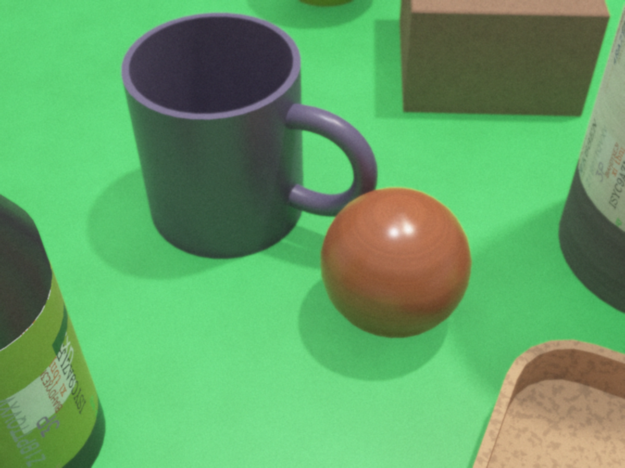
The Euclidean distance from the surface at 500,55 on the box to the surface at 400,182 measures 8 cm.
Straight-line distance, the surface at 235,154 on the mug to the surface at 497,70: 15 cm.
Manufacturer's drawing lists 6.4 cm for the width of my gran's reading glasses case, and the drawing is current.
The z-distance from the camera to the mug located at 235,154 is 32 cm.
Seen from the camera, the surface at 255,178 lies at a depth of 33 cm.
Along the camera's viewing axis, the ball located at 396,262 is 29 cm out.
